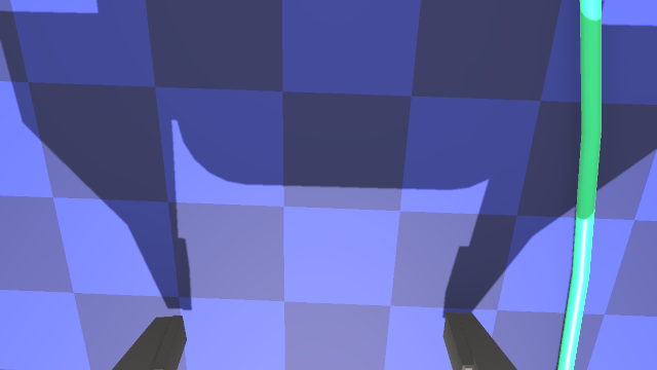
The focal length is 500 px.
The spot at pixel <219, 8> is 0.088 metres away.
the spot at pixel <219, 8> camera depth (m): 0.088
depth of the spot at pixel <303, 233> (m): 0.106
